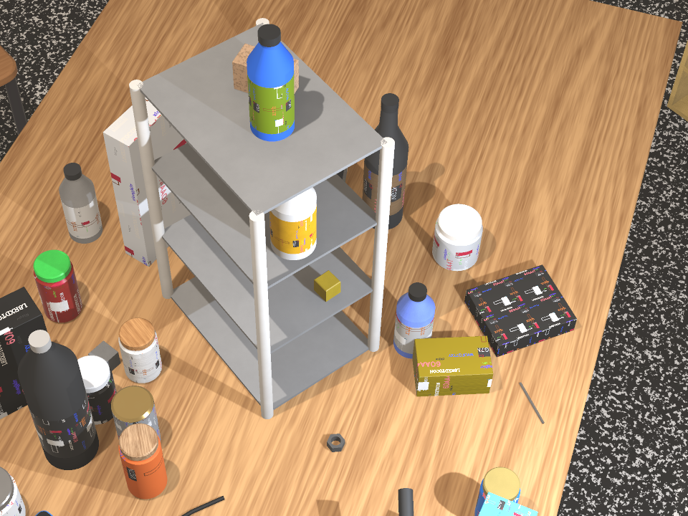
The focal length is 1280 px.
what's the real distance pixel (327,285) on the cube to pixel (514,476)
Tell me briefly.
~0.41 m

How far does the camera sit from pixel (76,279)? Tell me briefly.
Close to 2.17 m.

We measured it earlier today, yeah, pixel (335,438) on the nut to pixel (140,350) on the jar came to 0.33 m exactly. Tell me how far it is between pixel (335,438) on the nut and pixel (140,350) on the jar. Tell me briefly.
I get 0.33 m.

